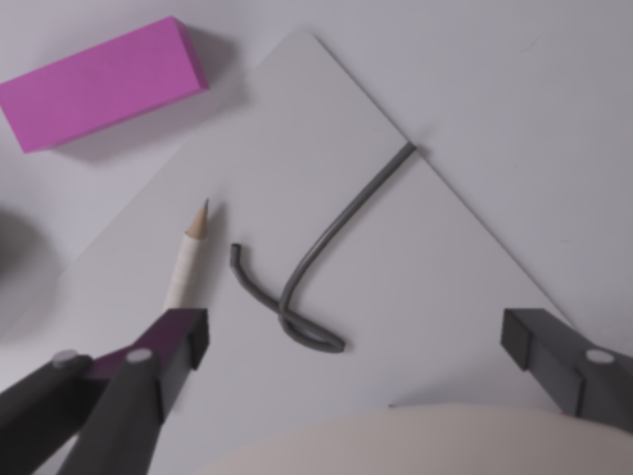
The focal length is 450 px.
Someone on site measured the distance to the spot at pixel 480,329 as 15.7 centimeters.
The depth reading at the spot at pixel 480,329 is 15.7 centimeters.
